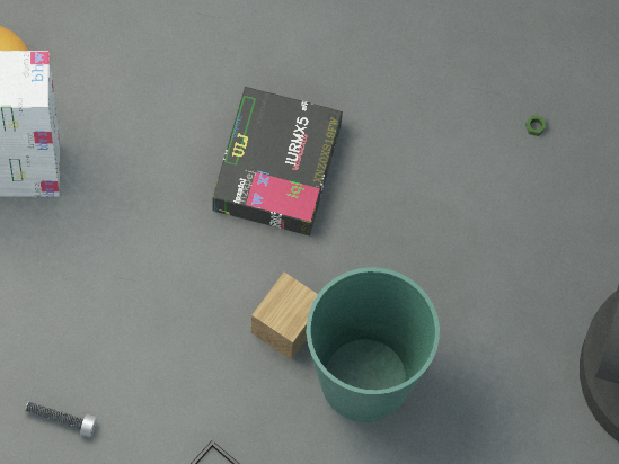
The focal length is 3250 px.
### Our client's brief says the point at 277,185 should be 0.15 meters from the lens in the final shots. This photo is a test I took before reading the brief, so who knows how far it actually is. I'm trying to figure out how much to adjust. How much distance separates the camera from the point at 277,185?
2.33 meters

